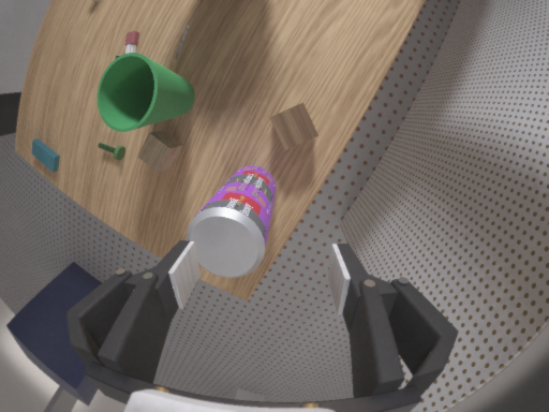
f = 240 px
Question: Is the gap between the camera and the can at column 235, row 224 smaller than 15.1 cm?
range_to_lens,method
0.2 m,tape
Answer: nope

